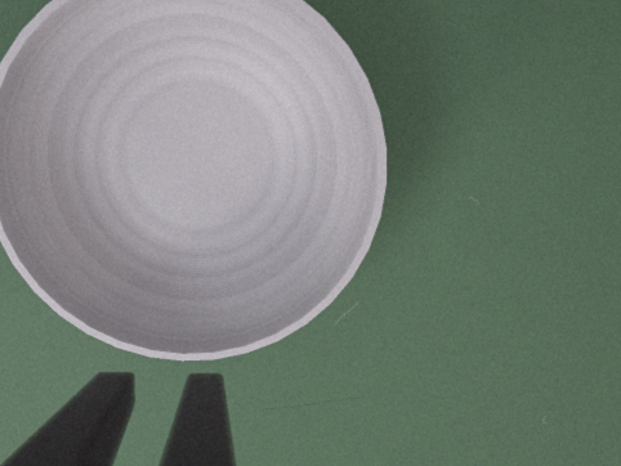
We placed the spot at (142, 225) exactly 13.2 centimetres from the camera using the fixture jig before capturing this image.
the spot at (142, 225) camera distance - 13.2 centimetres.
